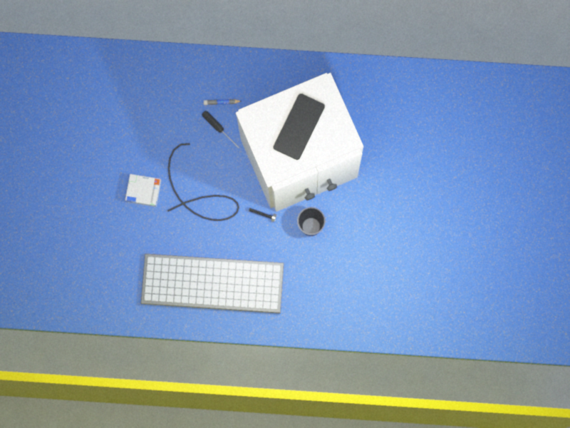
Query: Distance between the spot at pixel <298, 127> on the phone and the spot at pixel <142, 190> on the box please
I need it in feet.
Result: Around 1.7 feet
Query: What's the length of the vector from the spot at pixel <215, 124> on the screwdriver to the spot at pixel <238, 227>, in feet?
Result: Around 0.9 feet
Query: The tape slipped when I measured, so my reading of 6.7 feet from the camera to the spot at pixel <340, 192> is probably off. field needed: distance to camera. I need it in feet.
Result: Around 13.3 feet
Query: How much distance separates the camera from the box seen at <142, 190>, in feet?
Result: Around 13.2 feet
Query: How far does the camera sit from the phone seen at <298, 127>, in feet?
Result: Around 12.3 feet
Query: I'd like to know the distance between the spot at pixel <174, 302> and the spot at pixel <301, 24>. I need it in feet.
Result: Around 3.9 feet
